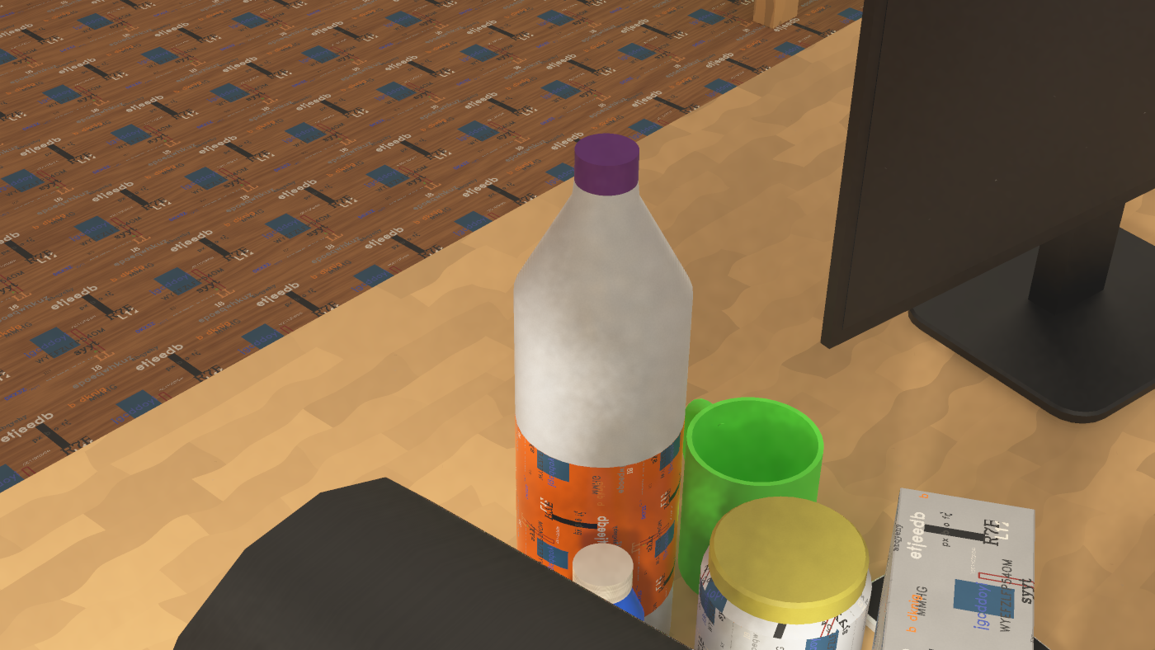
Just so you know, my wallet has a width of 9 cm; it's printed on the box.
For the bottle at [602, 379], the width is 8 cm.
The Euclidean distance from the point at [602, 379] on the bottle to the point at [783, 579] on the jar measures 13 cm.
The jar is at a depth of 78 cm.
